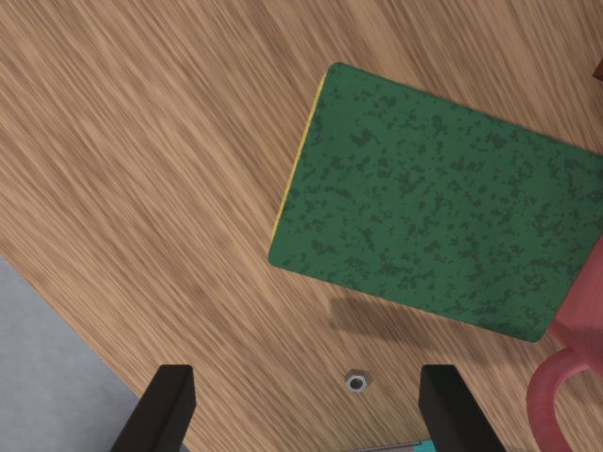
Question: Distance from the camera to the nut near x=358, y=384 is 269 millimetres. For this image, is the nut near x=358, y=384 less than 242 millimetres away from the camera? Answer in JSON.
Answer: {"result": false}

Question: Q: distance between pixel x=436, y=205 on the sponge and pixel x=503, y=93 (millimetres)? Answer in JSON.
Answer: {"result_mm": 90}

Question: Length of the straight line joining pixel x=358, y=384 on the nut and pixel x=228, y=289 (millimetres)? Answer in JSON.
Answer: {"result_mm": 114}

